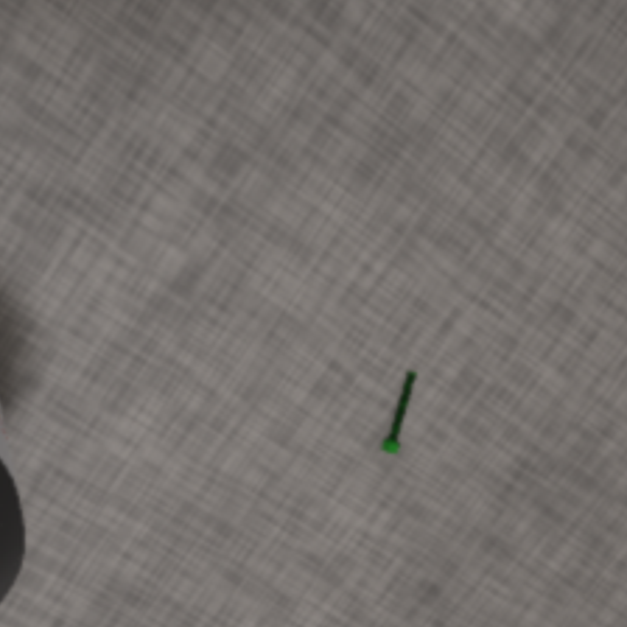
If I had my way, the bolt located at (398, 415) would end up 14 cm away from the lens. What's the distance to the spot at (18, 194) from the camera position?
43.2 cm
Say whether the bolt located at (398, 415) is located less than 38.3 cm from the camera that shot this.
no
